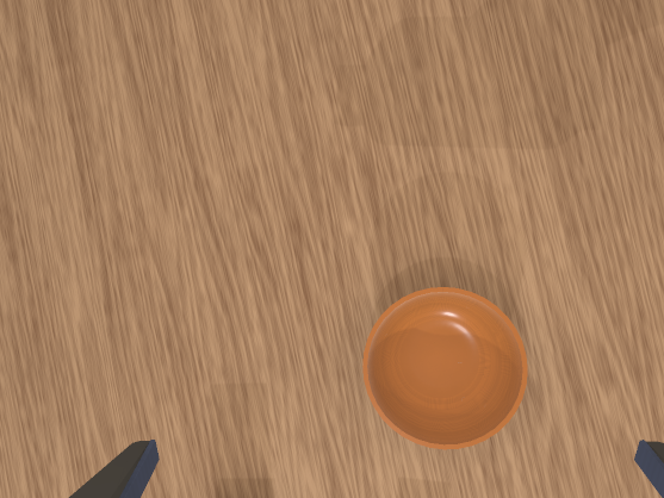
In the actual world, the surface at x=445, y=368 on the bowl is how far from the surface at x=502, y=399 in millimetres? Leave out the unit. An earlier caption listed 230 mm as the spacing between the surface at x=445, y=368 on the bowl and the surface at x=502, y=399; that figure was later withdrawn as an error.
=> 41
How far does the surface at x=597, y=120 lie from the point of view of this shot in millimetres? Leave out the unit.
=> 308
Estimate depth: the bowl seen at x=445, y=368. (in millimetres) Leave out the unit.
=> 310
